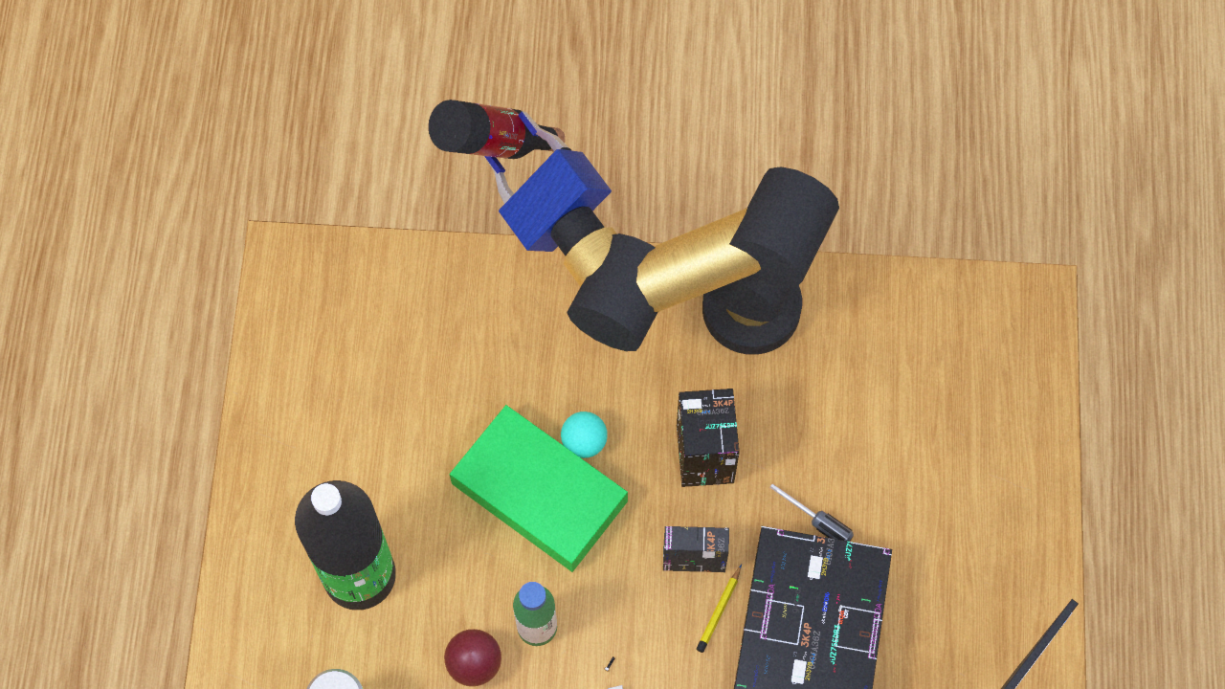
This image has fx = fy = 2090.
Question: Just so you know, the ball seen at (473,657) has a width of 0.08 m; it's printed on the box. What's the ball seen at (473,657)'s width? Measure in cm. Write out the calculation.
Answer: Physical size ~ 8.0 cm (your figure)
No estimate is needed, so the answer is 8.0 cm.
